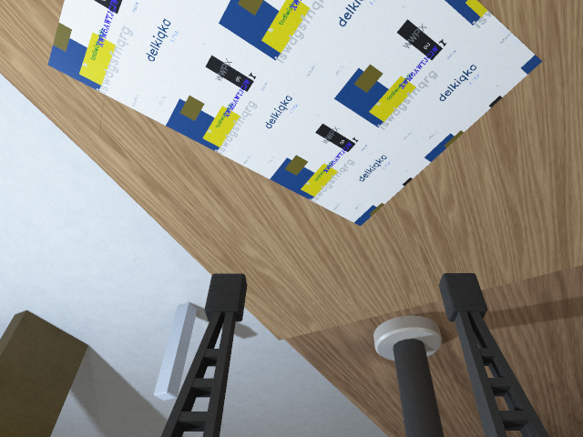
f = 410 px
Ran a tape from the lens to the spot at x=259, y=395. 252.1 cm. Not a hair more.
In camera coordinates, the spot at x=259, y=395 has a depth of 252.1 cm.
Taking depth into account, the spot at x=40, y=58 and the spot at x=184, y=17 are 11.4 cm apart.
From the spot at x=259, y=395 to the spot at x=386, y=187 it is 242 cm.
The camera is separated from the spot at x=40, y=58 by 31.2 cm.
